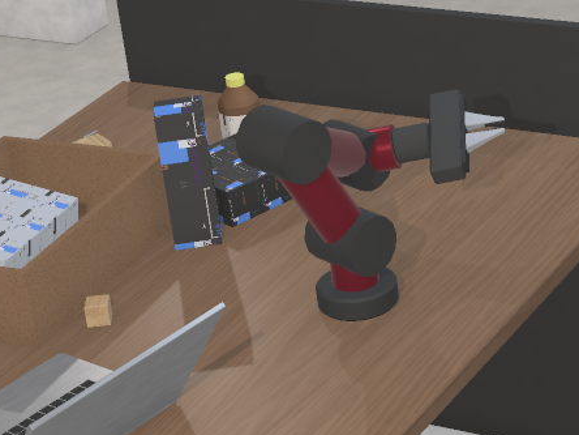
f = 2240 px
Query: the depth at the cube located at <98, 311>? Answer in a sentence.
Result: Its depth is about 3.19m.
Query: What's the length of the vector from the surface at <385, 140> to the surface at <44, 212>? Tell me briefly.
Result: 0.52m or so.
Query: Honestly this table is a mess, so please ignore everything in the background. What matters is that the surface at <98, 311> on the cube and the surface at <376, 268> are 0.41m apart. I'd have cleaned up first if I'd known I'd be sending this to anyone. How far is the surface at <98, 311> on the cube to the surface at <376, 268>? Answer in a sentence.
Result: That's given as 0.41m.
